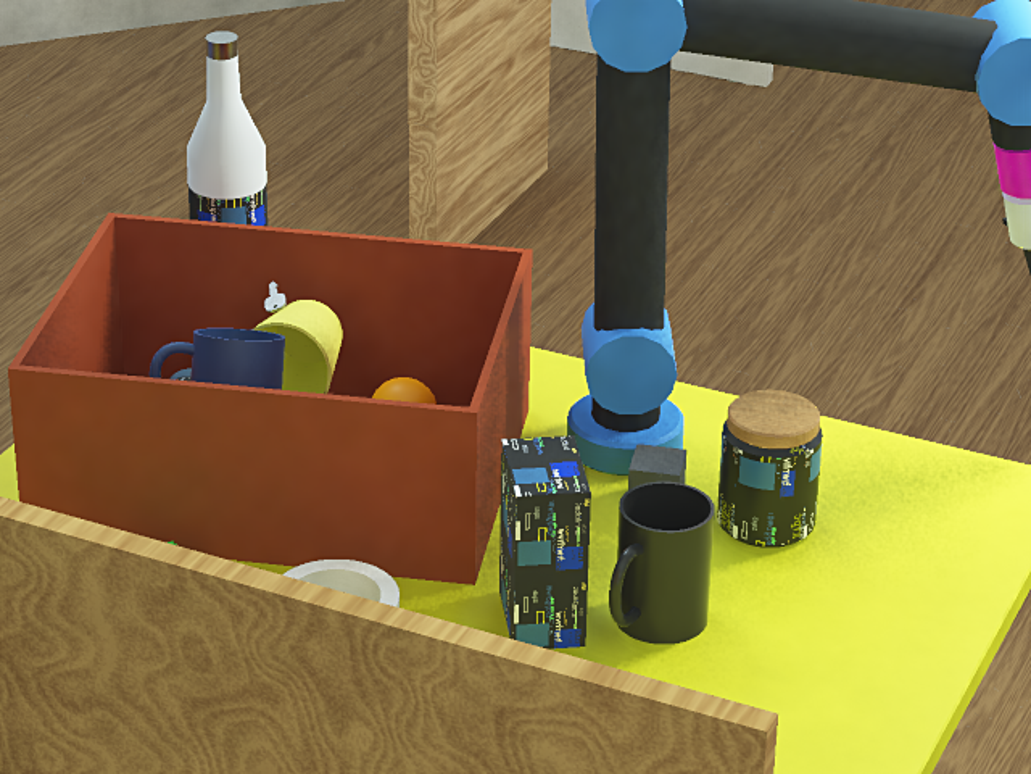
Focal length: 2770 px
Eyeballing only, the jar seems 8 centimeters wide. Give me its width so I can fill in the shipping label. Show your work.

Distance from the camera ≈ 239.5 cm
Edges: (721, 465), (819, 472)
Apparent span = √((819 - 721)² + (472 - 465)²) = 98 px
True span = distance from the camera × apparent span / focal length = 239.5 × 98 / 2770 = 8.5 cm
